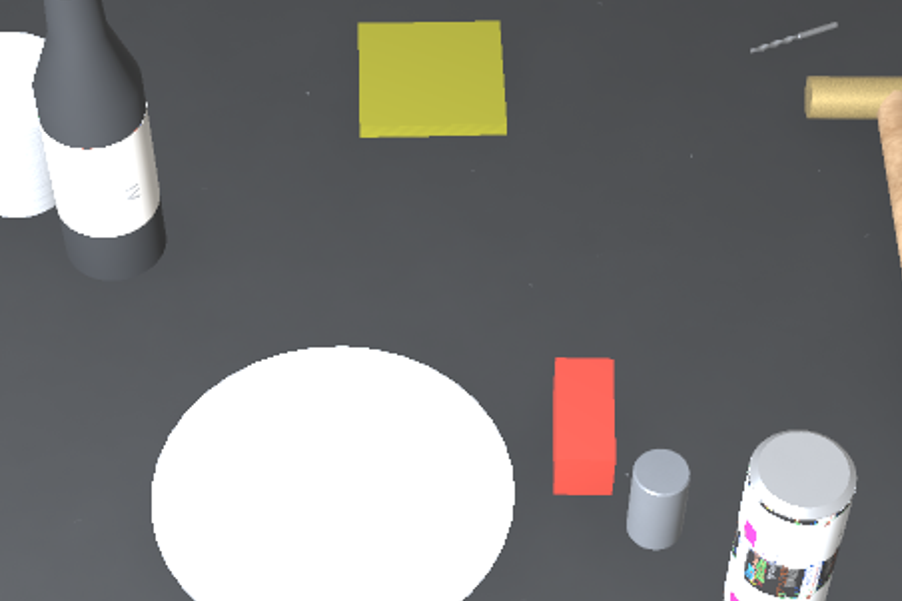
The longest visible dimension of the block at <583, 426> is 3 inches.
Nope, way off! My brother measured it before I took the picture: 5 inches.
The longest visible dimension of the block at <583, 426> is 5 inches.
